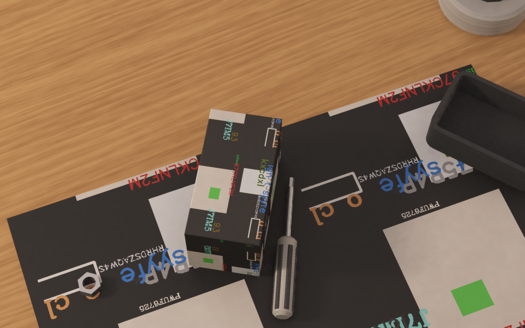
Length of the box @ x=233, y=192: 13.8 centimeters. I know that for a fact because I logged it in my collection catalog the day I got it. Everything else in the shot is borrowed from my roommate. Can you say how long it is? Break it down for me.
Actual span = 13.8 cm (from the question)
There's nothing to calculate: the length is 13.8 cm.
